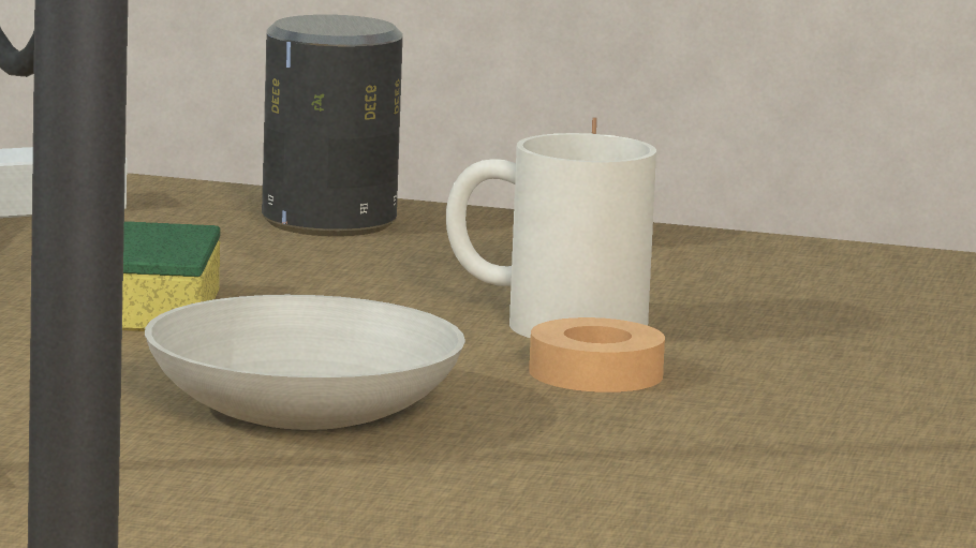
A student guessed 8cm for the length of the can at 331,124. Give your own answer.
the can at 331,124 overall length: 12cm
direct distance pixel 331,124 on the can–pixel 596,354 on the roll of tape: 32cm
